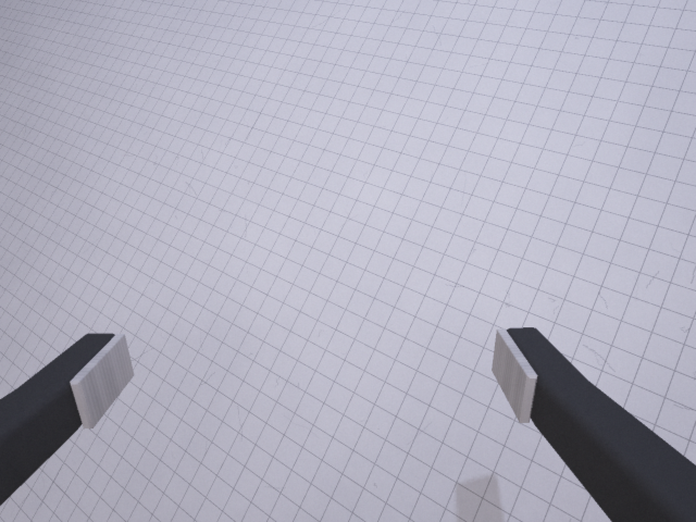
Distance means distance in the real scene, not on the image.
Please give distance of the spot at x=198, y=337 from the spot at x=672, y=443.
17.3 centimetres
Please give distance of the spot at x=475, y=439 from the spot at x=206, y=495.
10.4 centimetres
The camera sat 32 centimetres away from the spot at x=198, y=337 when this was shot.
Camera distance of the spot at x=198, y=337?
32 centimetres
